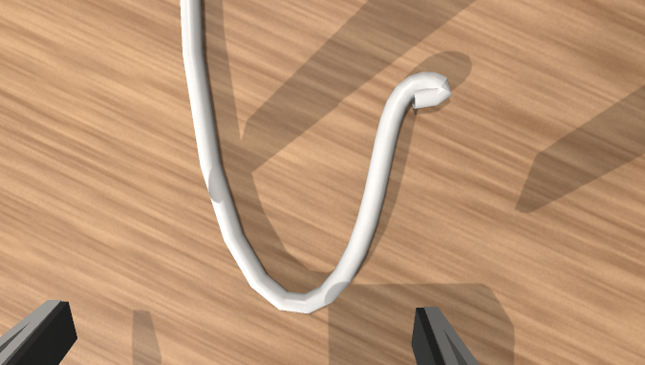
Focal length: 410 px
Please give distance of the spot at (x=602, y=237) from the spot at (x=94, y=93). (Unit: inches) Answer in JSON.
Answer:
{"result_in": 6.1}
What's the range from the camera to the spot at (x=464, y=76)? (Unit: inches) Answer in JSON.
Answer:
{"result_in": 4.6}
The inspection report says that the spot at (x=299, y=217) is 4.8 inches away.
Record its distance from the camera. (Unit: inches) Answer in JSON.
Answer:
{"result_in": 4.8}
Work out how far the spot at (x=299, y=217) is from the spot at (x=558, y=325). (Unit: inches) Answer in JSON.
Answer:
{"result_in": 3.2}
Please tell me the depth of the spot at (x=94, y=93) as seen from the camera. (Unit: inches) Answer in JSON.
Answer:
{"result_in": 4.8}
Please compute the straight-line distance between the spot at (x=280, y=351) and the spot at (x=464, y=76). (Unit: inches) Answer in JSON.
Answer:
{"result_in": 3.8}
